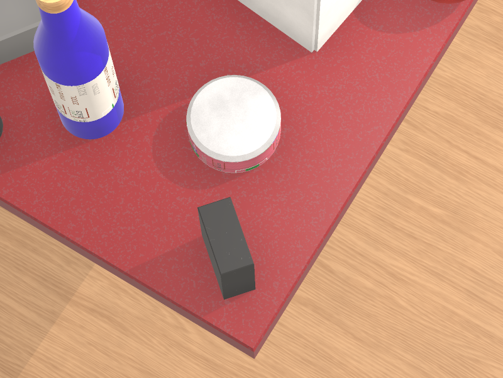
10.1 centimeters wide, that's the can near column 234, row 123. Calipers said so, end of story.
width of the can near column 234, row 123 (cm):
10.1
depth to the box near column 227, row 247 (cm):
129.3
